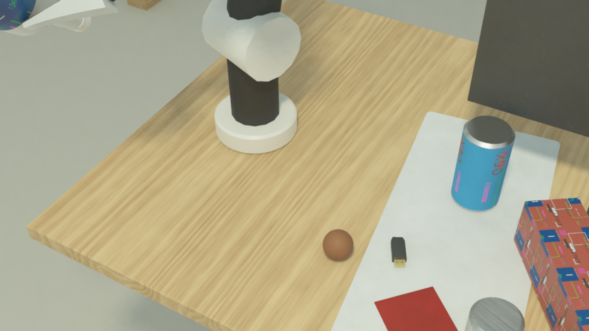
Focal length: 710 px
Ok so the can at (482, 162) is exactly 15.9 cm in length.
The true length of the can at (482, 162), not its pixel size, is 15.9 cm.
